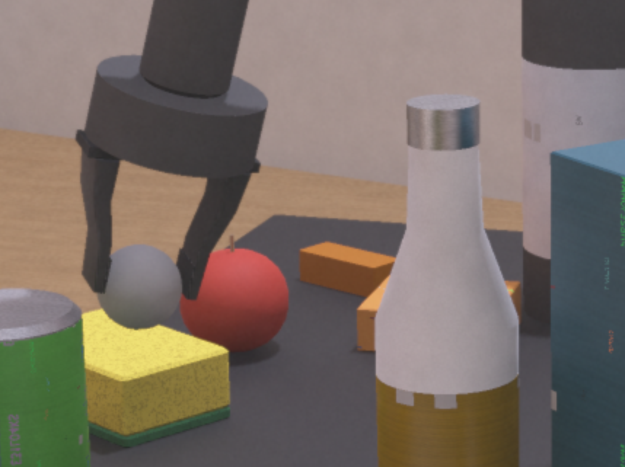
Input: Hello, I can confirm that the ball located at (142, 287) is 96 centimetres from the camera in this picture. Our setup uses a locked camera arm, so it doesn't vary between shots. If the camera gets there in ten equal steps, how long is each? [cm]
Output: 9.6 cm.
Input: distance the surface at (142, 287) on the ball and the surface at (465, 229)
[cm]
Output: Approx. 19.4 cm.
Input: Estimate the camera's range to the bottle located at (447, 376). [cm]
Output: Approx. 80.1 cm.
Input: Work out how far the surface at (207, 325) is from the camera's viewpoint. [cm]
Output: Approx. 111.3 cm.
